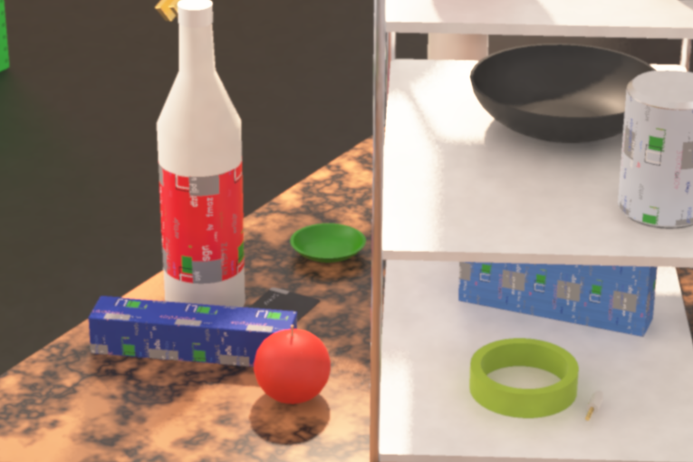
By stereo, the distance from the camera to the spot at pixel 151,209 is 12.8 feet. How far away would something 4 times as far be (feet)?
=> 51.2
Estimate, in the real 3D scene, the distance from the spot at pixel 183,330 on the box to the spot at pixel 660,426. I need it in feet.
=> 1.6
